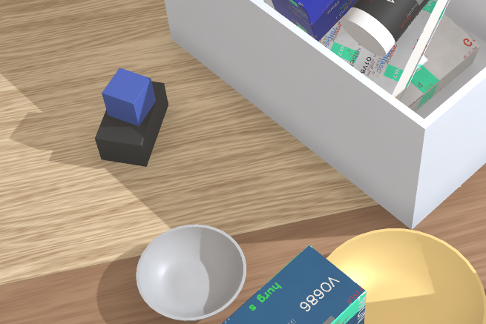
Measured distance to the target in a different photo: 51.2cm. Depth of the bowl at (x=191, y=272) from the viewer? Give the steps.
Actual span: about 10.7 cm
Endpoints: (136, 272), (245, 272)
Apparent span = 245 - 136 = 109 px
Focal length: about 1020 px
Distance = focal length * actual span / apparent span = 1020 * 10.7 / 109 = 100.1 cm
